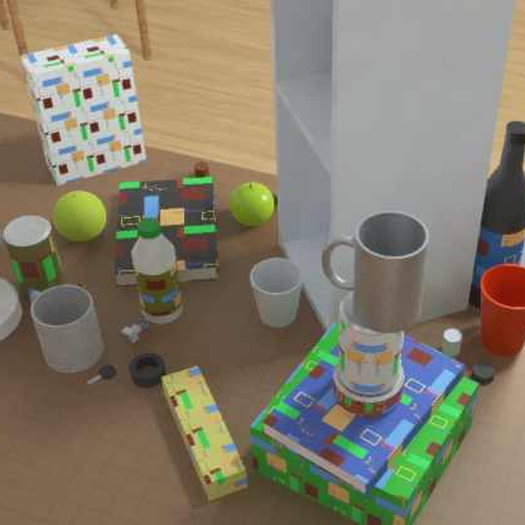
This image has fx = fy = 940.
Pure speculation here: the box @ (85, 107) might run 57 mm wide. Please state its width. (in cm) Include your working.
Distance from the camera ≈ 153.5 cm
Opposite edges: (37, 121), (135, 97)
Apparent size = sqrt((135 - 37)^2 + (121 - 97)^2) = 101 px
Physical size = distance from the camera * apparent size / focal length = 153.5 * 101 / 940 = 16.5 cm
